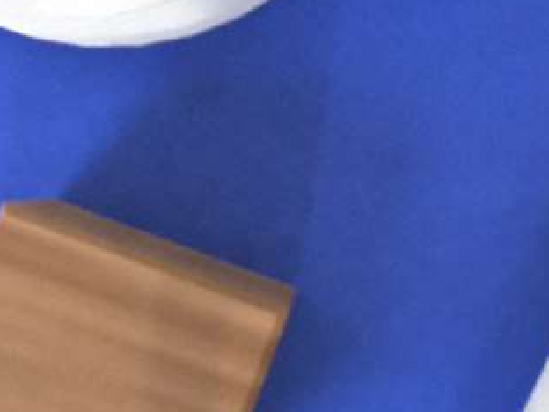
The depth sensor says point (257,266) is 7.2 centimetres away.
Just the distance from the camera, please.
7.2 centimetres
